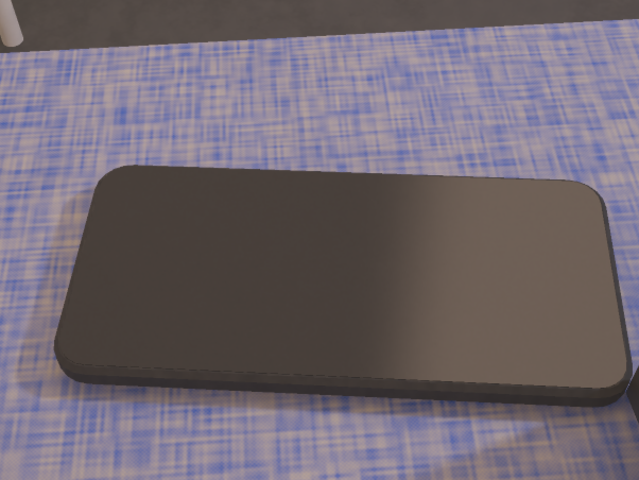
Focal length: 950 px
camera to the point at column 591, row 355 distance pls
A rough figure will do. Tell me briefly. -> Maybe 0.25m.
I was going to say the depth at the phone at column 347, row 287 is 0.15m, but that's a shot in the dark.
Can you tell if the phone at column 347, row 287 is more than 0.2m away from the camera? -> Yes.
